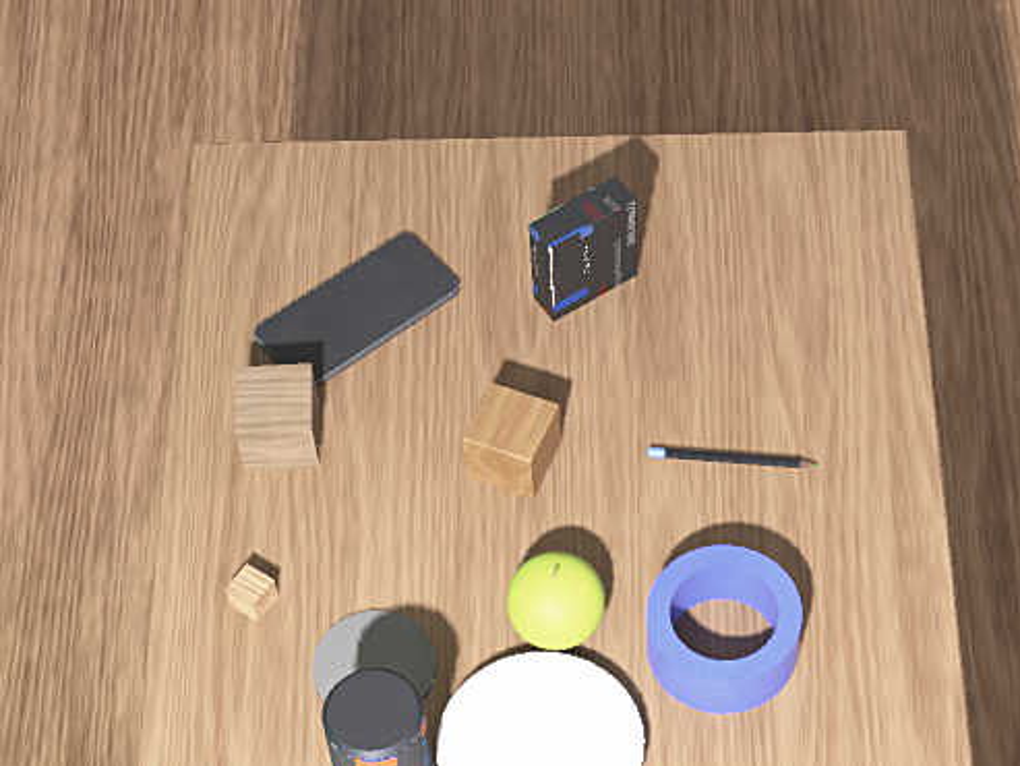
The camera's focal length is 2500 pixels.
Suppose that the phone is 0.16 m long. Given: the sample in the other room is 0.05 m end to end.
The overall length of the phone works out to 0.16 m.
